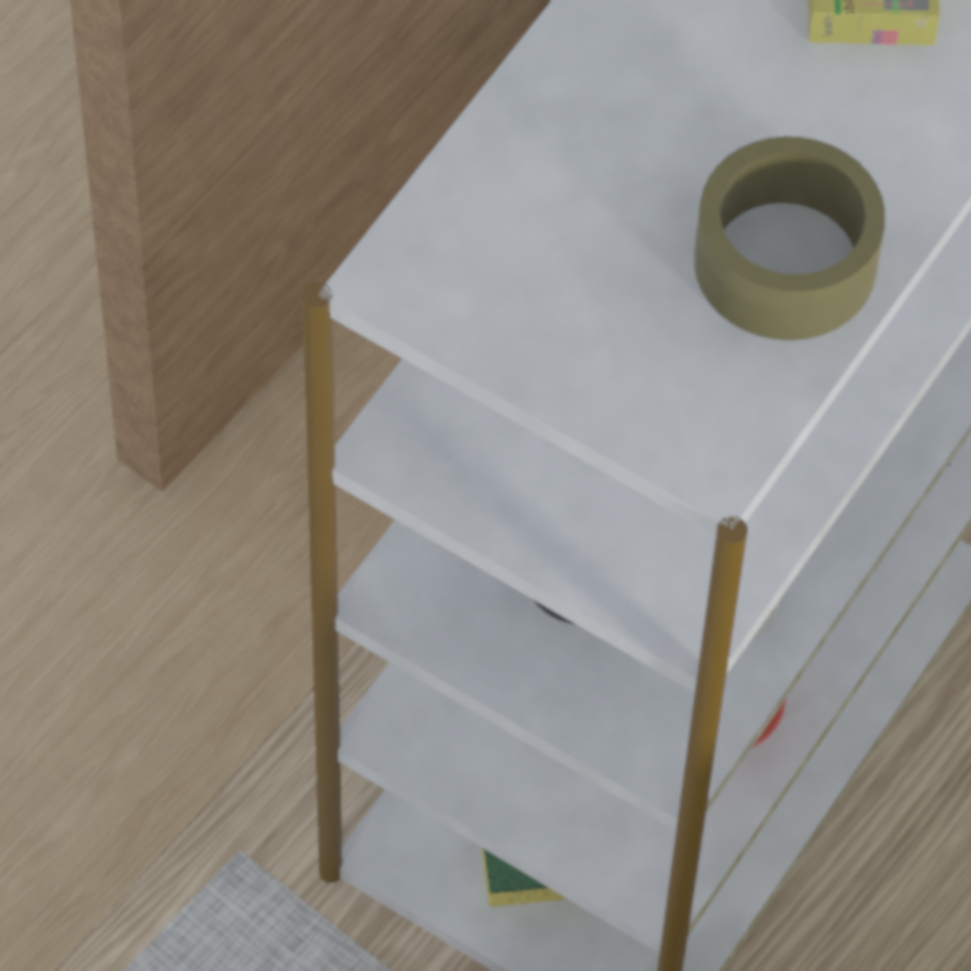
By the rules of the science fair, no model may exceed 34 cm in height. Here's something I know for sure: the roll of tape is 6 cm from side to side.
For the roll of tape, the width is 6 cm.
